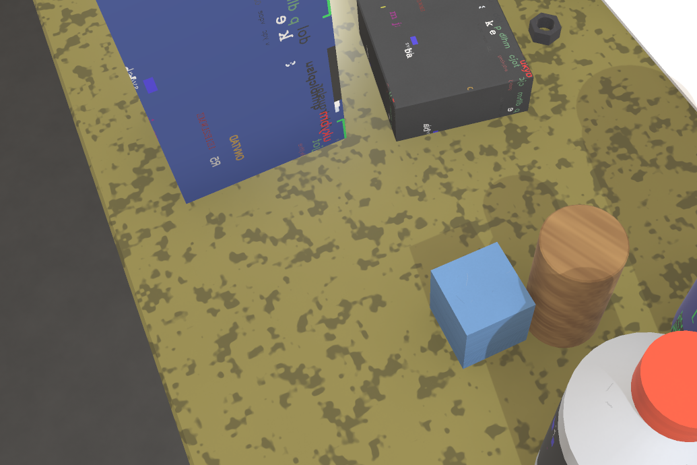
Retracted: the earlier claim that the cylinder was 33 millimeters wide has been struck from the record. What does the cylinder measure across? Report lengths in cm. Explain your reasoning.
Depth ≈ 34.5 cm
Edges: (533, 259), (612, 293)
Apparent span = sqrt((612 - 533)^2 + (293 - 259)^2) = 86 px
Focal length ≈ 840 px
True span = depth * apparent span / focal length = 34.5 * 86 / 840 = 3.5 cm
